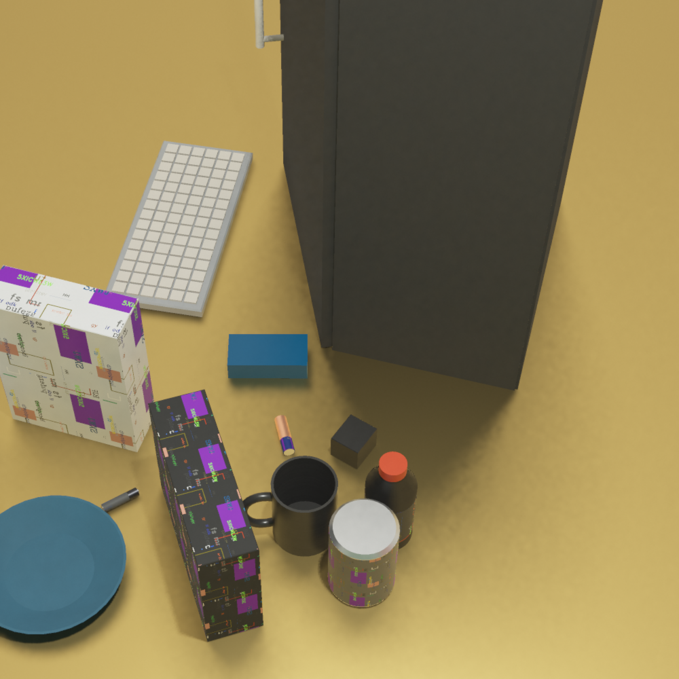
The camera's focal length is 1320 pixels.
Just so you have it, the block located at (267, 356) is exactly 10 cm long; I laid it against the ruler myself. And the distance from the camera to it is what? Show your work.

True size = 10.0 cm (your figure)
Edge pixels: (227, 356), (307, 356)
Size in the image = 307 - 227 = 80 px
Depth = focal length * true size / size in the image = 1320 * 10.0 / 80 = 165.0 cm
